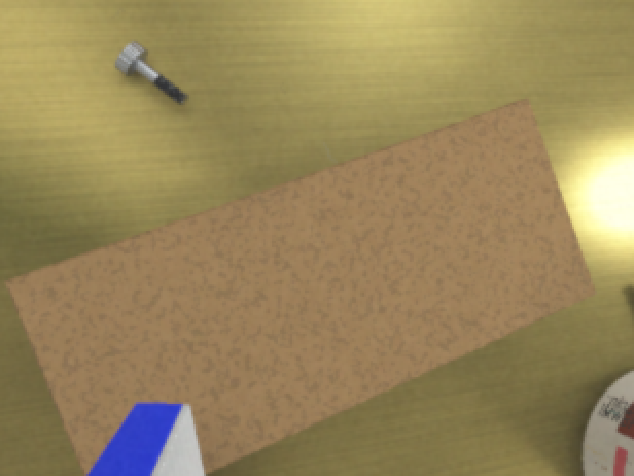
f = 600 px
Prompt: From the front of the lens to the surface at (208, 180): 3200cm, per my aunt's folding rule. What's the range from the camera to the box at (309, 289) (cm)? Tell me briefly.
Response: Looks like 18.8cm.

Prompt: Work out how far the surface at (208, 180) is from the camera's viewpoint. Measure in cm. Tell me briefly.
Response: That 3200cm doesn't fit this picture. I'd estimate 22.9cm.

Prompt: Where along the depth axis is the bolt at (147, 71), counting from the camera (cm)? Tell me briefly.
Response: Estimated at 21.8cm.

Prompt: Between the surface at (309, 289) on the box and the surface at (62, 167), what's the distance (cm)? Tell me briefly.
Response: 10.2cm

